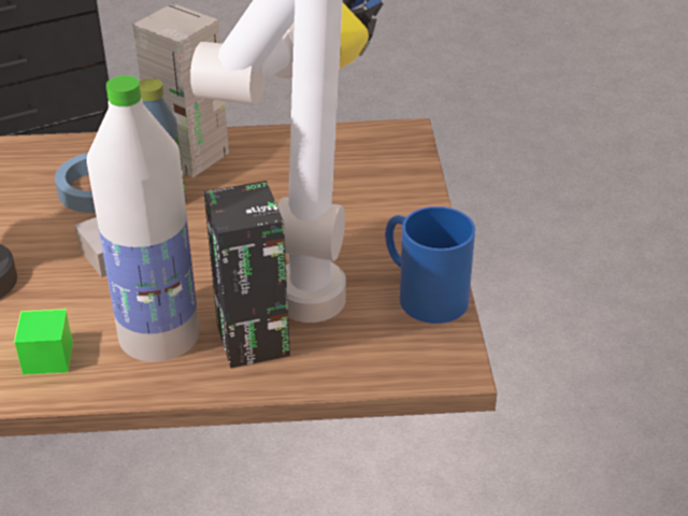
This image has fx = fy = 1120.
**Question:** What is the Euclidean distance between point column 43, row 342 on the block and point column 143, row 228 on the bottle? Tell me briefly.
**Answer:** approx 6.9 inches

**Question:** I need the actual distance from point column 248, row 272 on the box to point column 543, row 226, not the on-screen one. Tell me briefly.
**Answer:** Just about 70.1 inches.

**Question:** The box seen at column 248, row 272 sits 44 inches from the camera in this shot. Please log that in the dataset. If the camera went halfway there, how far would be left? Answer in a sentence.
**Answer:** That comes to 22 inches.

